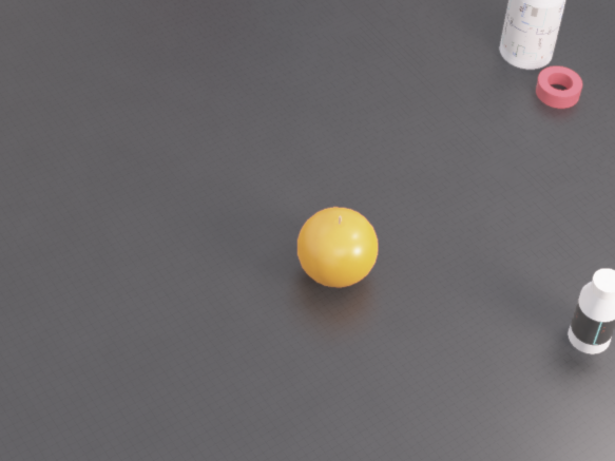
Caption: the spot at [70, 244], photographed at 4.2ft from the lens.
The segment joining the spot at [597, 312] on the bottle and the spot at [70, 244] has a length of 1.7ft.
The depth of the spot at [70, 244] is 4.2ft.
